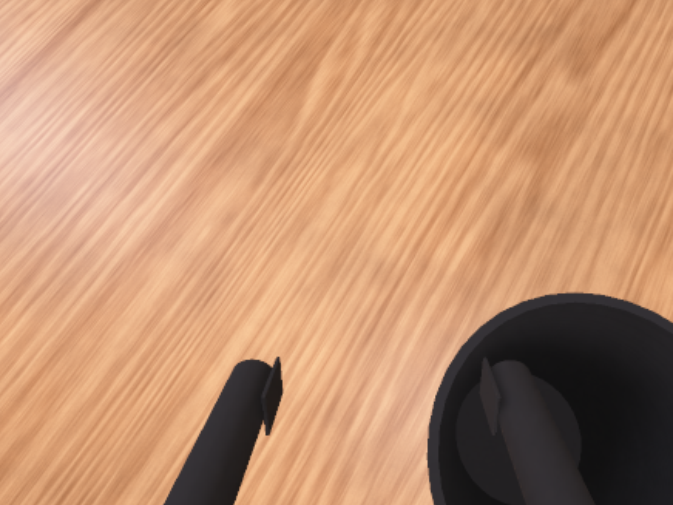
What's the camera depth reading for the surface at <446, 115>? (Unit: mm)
about 260 mm
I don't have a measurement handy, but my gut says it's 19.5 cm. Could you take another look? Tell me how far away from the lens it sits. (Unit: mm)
about 260 mm
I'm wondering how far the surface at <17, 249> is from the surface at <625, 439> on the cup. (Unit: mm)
about 320 mm
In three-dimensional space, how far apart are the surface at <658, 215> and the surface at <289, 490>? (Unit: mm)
about 234 mm
